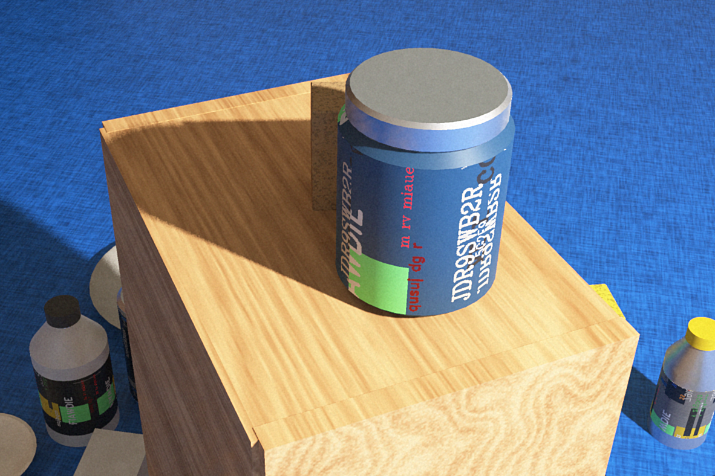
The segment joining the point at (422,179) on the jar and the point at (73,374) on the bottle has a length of 548 millimetres.
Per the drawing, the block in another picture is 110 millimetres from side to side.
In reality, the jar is 79 millimetres wide.
